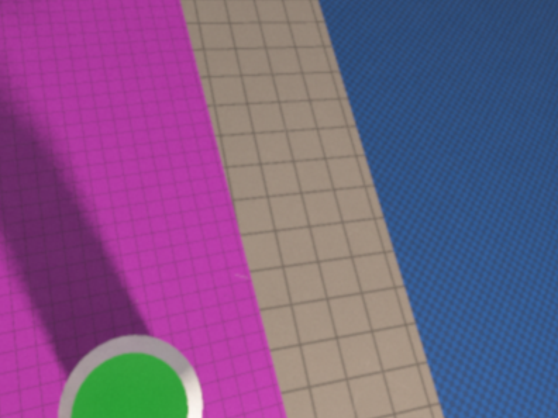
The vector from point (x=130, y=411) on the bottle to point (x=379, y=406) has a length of 21 centimetres.
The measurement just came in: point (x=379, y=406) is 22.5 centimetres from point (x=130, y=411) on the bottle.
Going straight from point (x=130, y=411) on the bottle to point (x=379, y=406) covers 22.5 centimetres.
